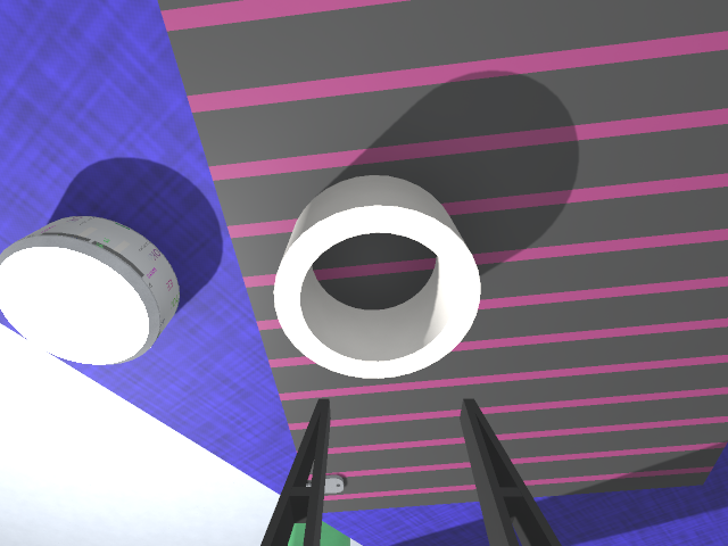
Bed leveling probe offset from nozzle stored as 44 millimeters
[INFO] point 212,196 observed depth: 208 millimeters
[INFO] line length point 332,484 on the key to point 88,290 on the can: 255 millimeters
